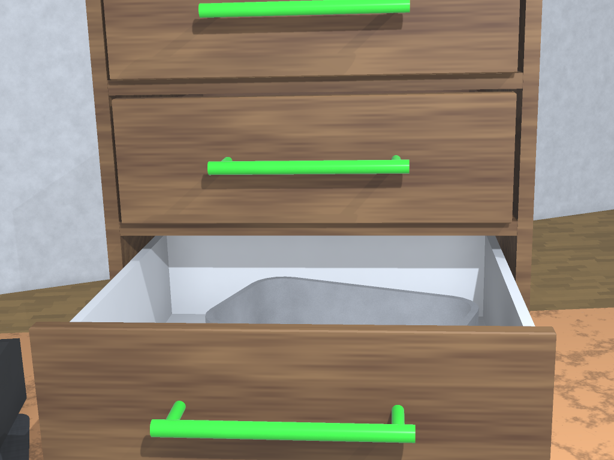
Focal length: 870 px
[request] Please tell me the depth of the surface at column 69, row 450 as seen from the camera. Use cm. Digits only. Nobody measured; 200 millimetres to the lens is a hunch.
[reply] 57.6
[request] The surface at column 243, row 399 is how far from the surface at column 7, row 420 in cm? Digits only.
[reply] 47.9
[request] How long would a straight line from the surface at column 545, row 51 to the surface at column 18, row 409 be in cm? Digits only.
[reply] 427
